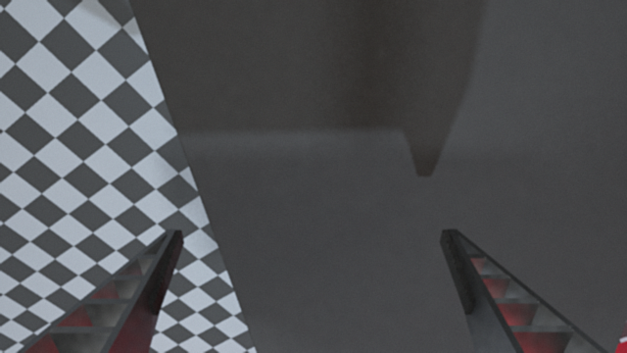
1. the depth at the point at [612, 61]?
4.7 inches.
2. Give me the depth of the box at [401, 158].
5.3 inches.
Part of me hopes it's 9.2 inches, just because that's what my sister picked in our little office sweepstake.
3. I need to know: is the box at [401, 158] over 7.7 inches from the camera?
No.
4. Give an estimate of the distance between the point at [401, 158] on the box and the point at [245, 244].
2.4 inches.
